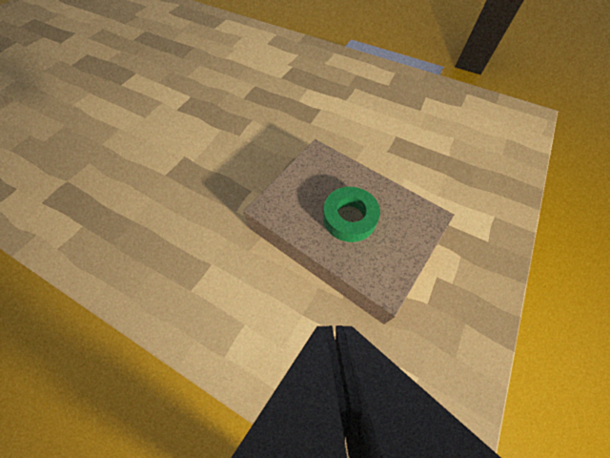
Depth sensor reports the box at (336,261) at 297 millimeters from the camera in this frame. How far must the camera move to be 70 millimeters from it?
227 millimeters.
